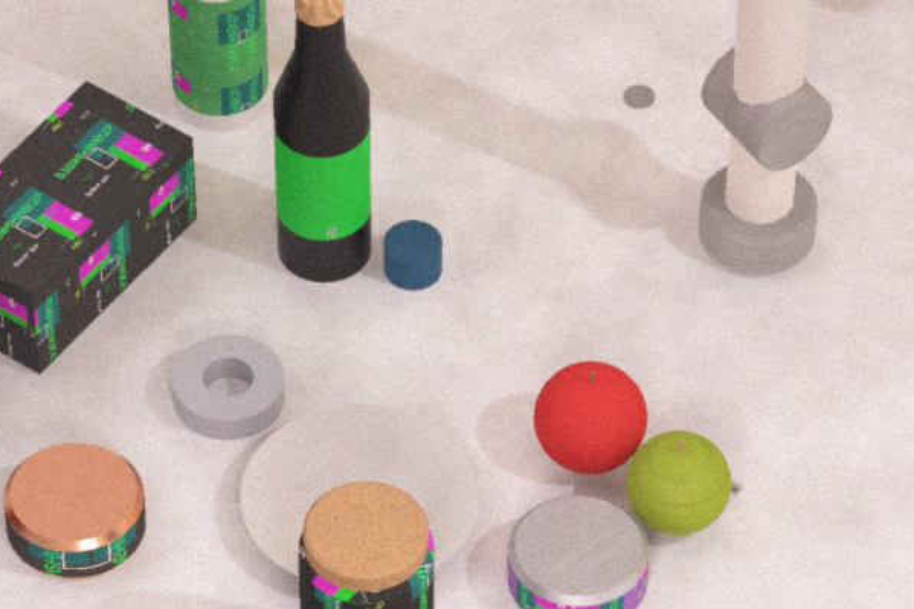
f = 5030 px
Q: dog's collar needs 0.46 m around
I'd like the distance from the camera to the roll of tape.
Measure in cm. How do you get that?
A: Actual size: about 6.9 cm
Opposite edges: (173, 386), (284, 386)
Size in the image = 284 - 173 = 111 px
Distance from the camera = focal length * actual size / size in the image = 5030 * 6.9 / 111 = 312.7 cm
